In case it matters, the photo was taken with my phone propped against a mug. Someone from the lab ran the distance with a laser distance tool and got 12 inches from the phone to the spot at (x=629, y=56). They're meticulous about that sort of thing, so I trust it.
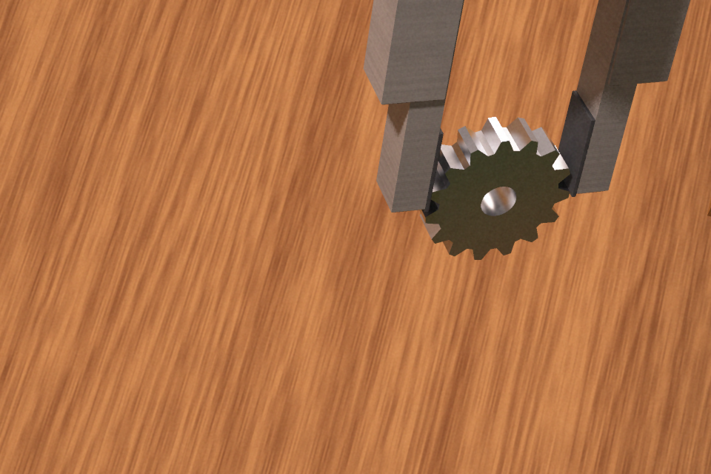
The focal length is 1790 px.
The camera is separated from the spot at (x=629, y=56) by 12 inches.
